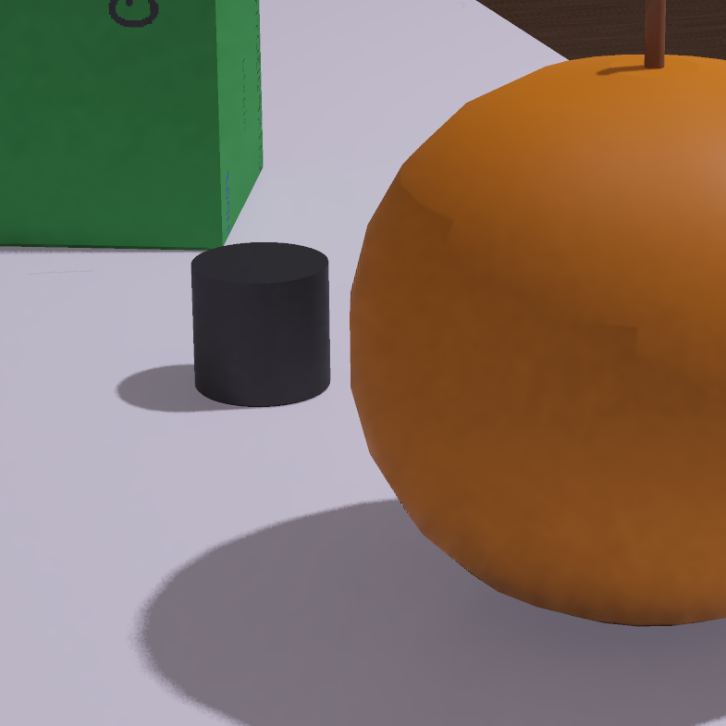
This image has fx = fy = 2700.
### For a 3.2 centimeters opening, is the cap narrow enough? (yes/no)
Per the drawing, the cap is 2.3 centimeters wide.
yes

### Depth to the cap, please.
45.4 centimeters.

